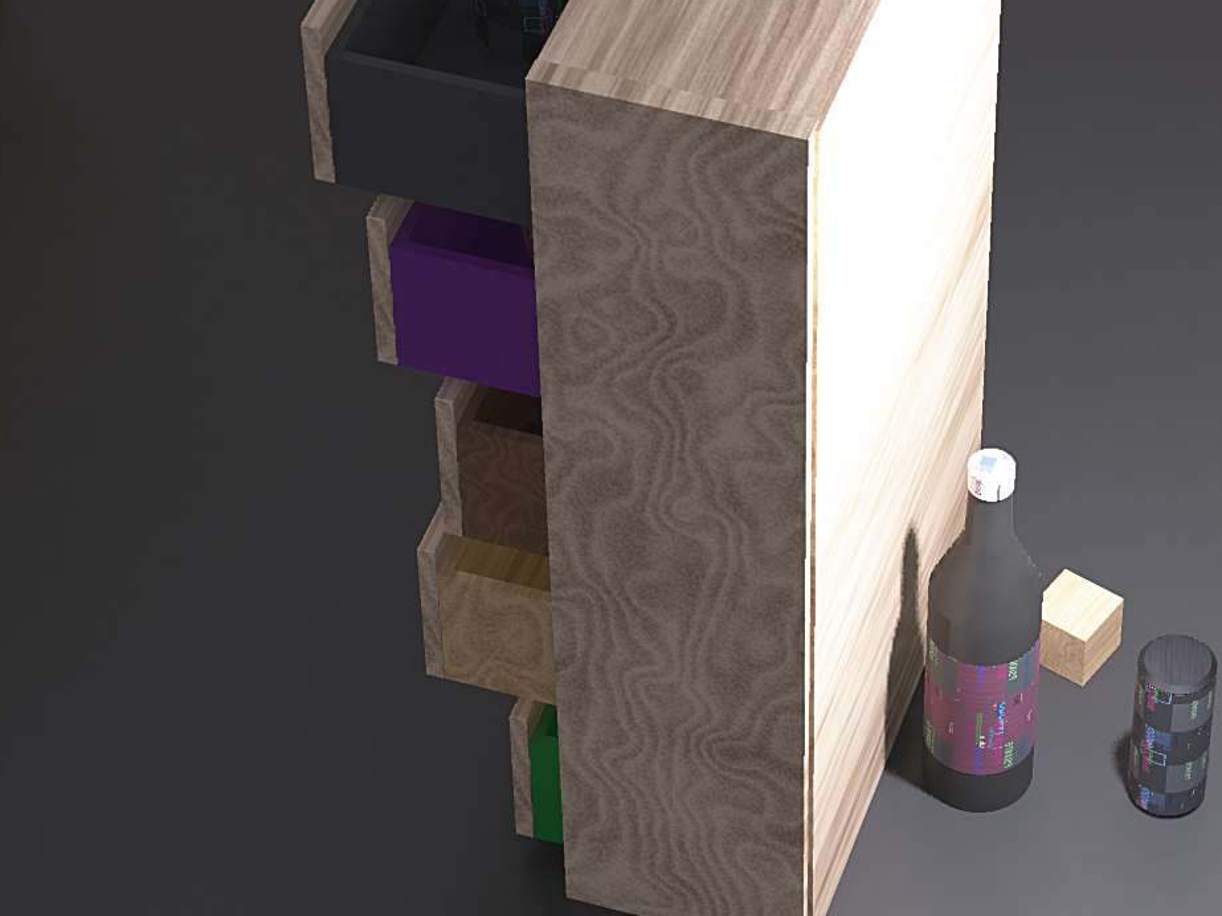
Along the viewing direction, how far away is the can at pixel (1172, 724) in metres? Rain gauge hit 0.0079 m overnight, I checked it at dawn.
3.11 m

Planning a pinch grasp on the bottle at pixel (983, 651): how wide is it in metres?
0.07 m

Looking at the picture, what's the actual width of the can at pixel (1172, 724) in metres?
0.05 m

